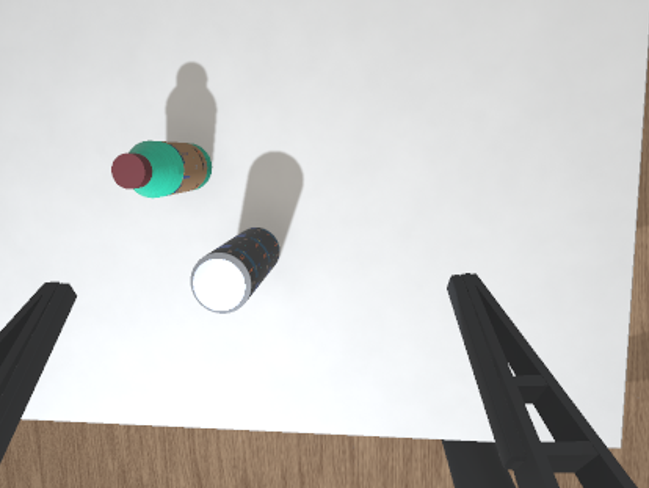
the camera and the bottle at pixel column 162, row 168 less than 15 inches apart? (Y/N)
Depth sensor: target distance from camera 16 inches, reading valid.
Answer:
N
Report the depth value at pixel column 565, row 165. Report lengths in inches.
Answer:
19.1 inches
